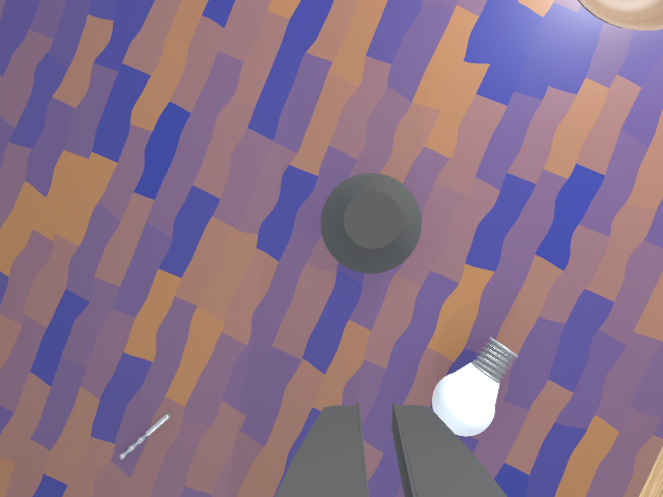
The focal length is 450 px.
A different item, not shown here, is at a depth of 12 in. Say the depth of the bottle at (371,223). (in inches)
The bottle at (371,223) sits about 9.2 in away.
